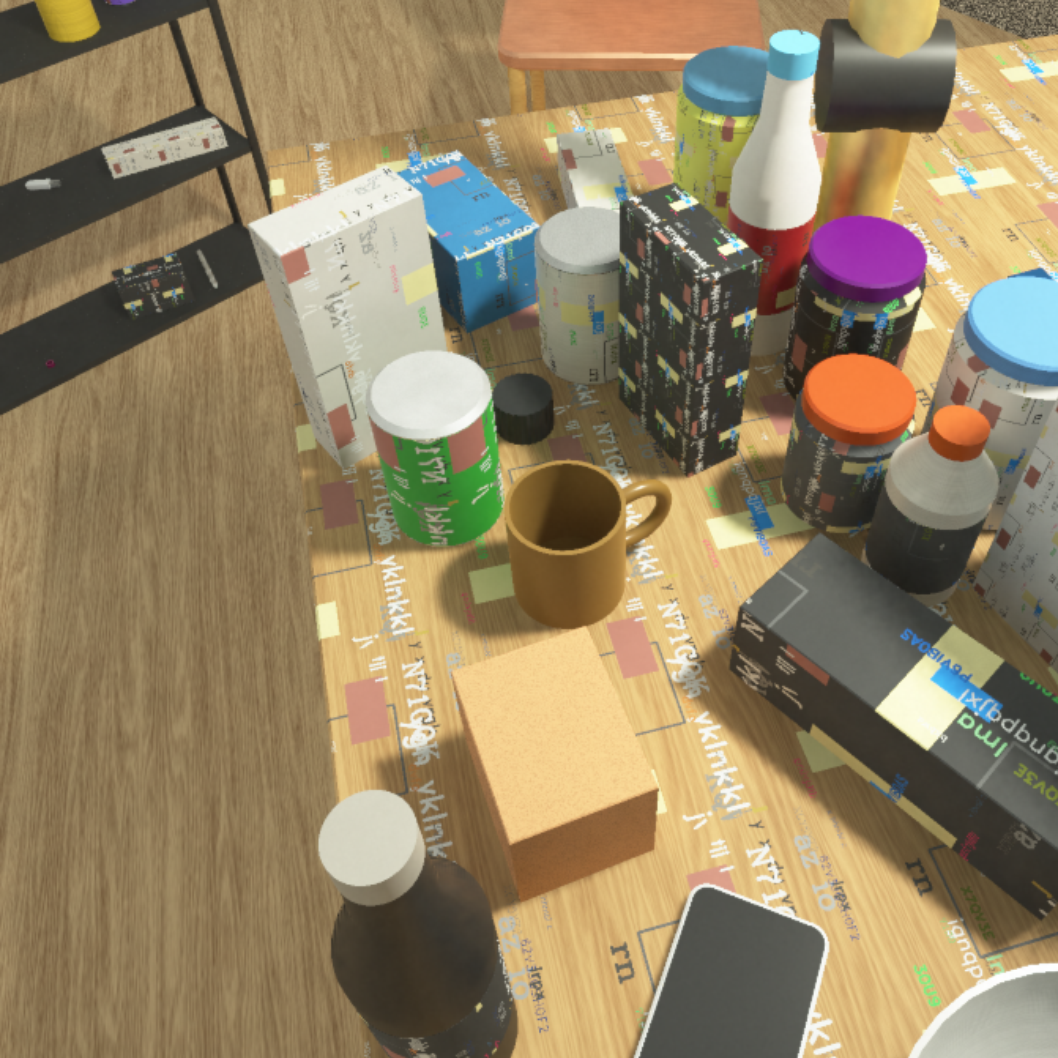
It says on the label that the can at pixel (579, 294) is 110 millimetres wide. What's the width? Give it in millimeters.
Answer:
110
